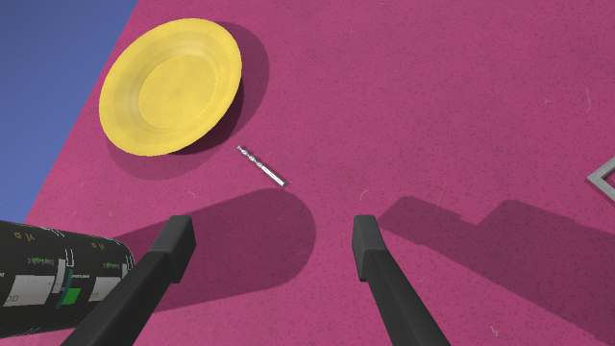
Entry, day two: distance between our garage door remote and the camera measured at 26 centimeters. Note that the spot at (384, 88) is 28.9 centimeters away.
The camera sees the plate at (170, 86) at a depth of 34.2 centimeters.
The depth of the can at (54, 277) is 21 centimeters.
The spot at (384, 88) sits 28.9 centimeters from the camera.
